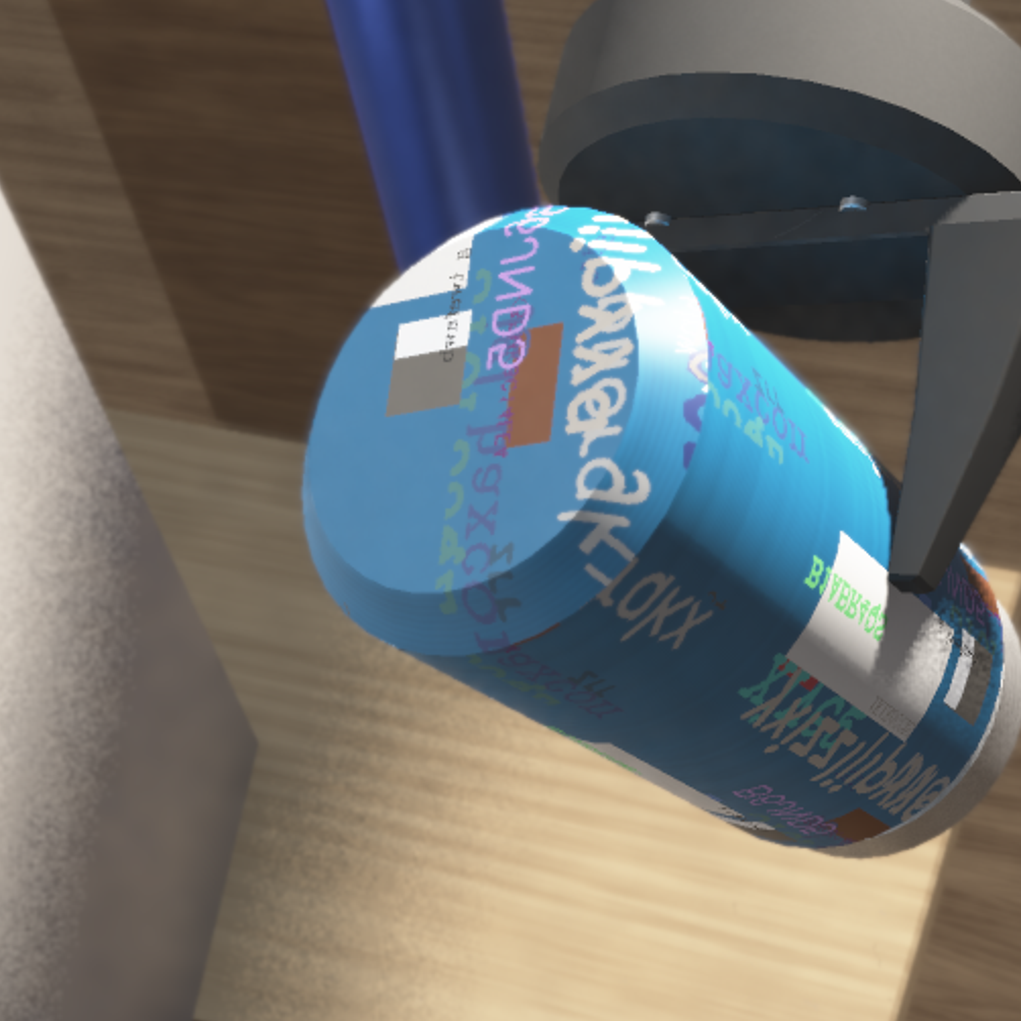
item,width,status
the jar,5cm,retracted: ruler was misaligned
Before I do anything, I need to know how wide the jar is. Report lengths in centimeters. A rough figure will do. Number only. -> 6
